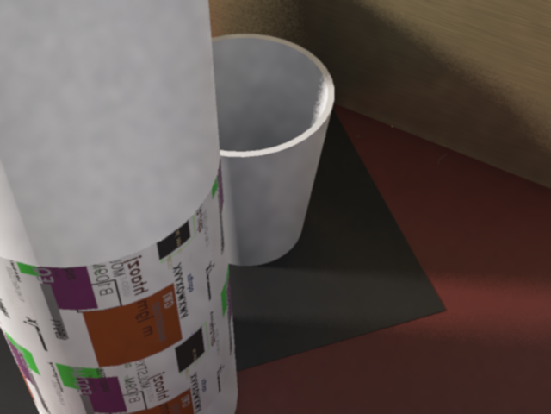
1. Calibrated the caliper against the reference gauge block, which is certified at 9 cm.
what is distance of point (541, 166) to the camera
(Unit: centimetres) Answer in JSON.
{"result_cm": 46}
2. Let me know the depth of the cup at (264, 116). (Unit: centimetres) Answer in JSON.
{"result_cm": 44.4}
